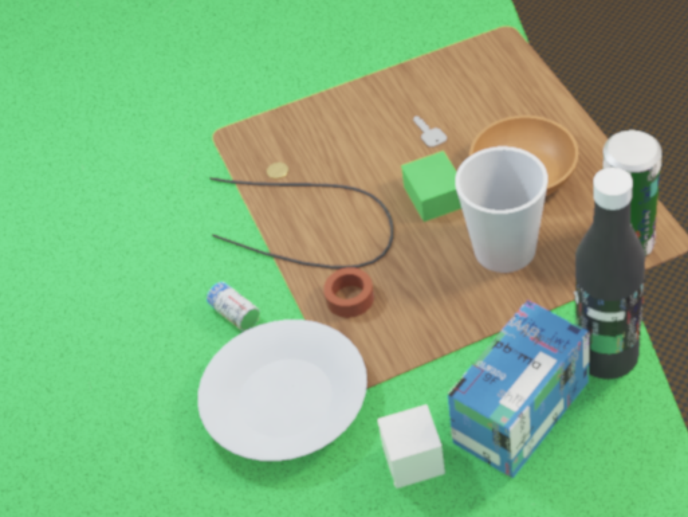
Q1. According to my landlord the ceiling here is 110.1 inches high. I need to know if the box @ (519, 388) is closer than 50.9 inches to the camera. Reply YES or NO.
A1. YES.

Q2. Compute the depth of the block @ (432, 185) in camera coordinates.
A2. 53.1 inches.

